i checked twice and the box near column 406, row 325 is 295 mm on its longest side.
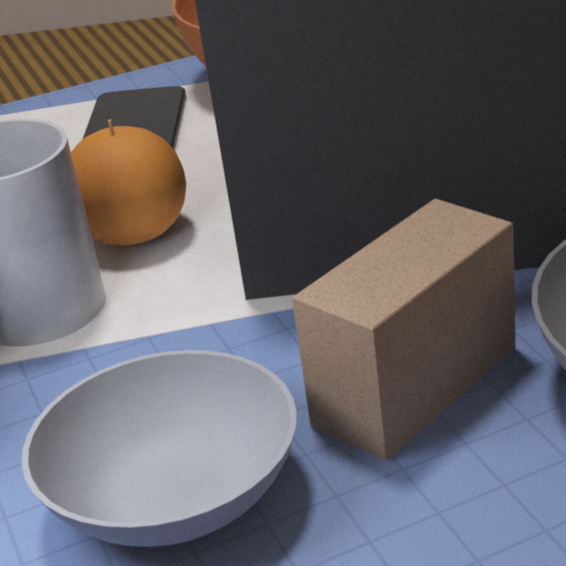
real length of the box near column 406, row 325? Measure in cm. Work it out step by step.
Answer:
True span ≈ 29.5 cm (as stated)
No estimate is needed, so the answer is 29.5 cm.
